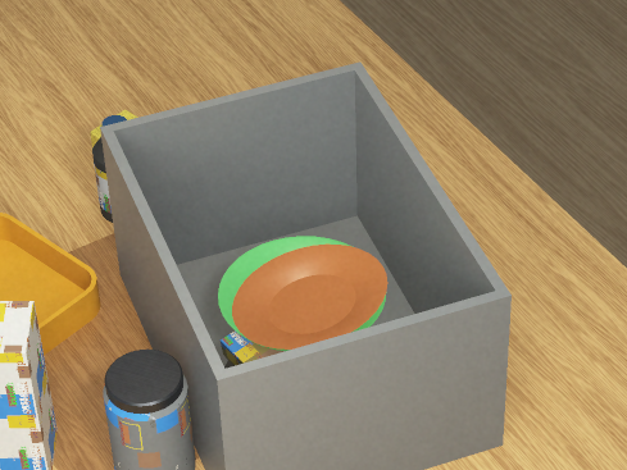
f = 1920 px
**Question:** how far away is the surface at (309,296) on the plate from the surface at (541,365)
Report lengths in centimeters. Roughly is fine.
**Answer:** 27 centimetres

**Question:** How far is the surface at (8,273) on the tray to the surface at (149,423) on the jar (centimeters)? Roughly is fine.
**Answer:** 41 centimetres

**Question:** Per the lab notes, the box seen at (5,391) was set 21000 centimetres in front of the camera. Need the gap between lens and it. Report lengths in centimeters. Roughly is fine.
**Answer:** About 189 centimetres, going by the photo. Is 21000 centimetres a typo?

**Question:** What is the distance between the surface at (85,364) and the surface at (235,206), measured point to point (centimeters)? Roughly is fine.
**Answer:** 25 centimetres

